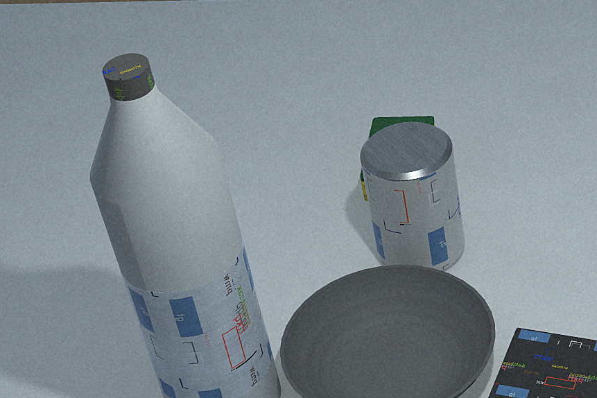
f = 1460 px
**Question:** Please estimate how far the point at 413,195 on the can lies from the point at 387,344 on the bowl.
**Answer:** Estimated: 4.6 in.

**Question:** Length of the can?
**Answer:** It's 4.6 in long.

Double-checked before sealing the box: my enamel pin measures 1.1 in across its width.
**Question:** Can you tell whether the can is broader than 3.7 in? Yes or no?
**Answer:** no

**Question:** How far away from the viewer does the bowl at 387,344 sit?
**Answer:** It's about 44.8 in away.

